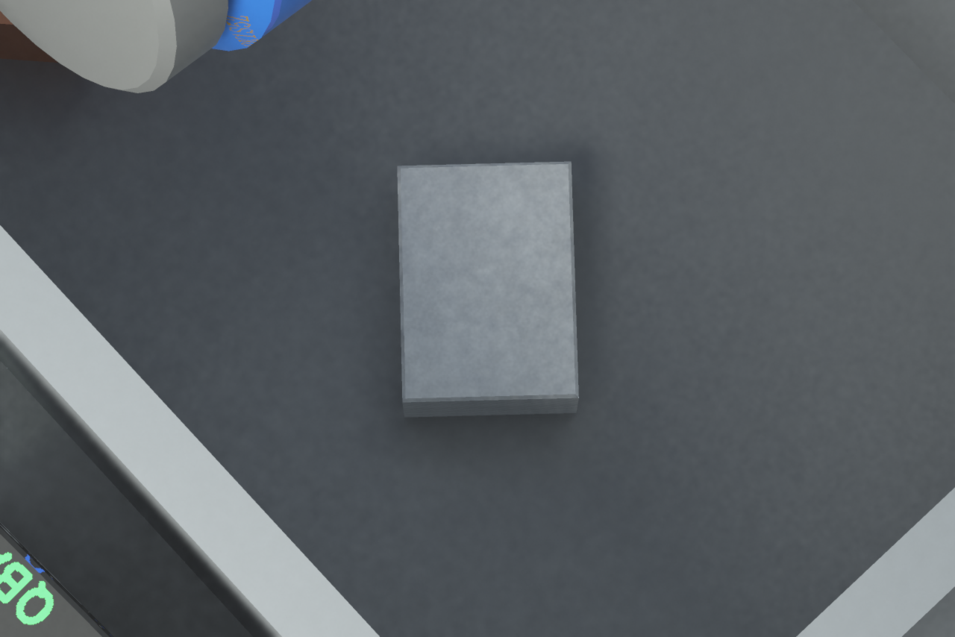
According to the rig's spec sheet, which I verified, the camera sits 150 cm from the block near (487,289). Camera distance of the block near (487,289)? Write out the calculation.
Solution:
Depth = 150.0 cm (as stated)
No estimate is needed, so the answer is 150.0 cm.
